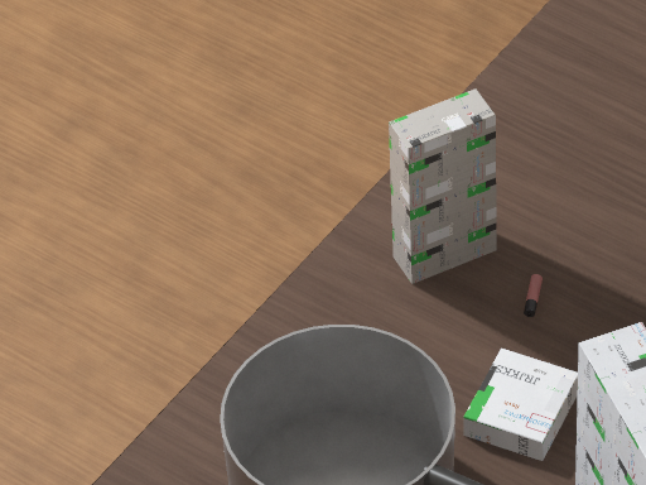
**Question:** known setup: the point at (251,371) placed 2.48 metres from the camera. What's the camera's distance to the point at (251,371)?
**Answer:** 2.48 metres

